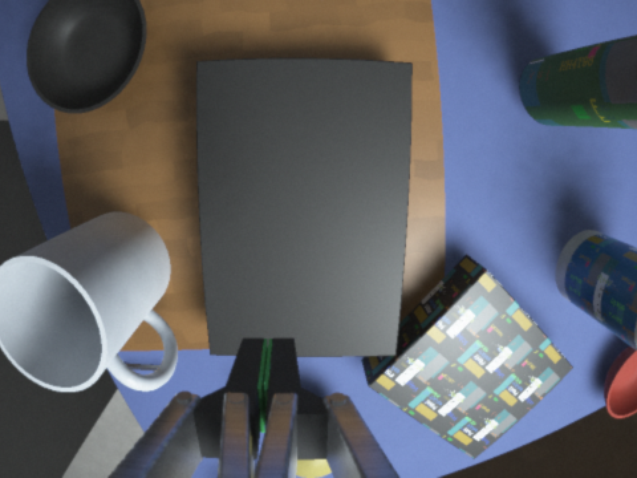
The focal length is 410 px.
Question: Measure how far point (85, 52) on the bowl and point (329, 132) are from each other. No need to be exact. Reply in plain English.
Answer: Somewhere around 0.19m.

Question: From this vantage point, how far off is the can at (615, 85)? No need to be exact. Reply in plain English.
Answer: It's 0.16m away.

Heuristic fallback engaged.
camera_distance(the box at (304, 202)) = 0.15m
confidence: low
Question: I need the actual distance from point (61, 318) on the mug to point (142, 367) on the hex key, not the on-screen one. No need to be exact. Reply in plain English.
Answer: Straight line: 0.09m.

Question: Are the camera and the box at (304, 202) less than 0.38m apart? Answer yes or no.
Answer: yes

